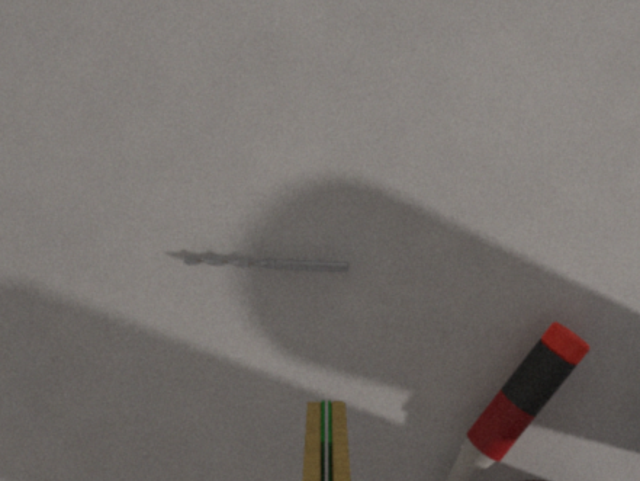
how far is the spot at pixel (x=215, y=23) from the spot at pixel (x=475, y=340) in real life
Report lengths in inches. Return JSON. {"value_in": 6.6}
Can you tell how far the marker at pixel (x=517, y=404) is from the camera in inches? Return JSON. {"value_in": 10}
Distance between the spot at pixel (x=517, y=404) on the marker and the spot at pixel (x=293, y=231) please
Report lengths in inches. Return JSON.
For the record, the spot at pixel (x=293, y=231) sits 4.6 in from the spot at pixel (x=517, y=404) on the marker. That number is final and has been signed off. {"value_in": 4.6}
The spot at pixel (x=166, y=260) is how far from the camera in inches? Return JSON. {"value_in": 10.4}
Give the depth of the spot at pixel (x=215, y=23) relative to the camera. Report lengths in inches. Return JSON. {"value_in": 9.5}
